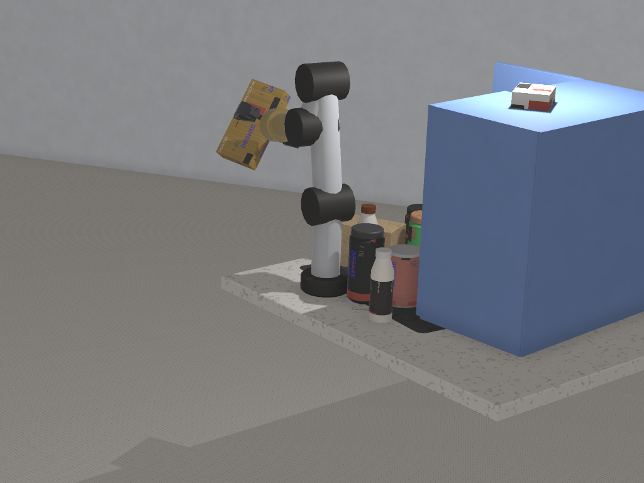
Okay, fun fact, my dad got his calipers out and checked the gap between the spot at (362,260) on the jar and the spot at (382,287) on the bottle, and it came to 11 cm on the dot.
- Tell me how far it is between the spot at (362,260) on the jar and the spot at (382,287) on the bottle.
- The segment joining the spot at (362,260) on the jar and the spot at (382,287) on the bottle has a length of 11 cm.
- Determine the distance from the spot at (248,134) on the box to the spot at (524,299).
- The distance from the spot at (248,134) on the box to the spot at (524,299) is 85 cm.
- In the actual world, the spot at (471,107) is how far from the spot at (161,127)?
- The distance from the spot at (471,107) to the spot at (161,127) is 378 cm.
